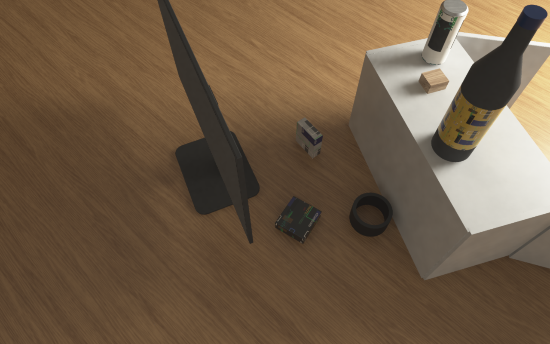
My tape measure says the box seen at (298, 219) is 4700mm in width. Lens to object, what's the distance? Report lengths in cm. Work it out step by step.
4700mm can't be right, so I'll go by the picture.
Physical size ≈ 8.0 cm
Endpoints: (283, 210), (312, 228)
Apparent size = √((312 - 283)² + (228 - 210)²) = 34 px
Focal length ≈ 410 px
Distance = focal length × physical size / apparent size = 410 × 8.0 / 34 = 96.5 cm
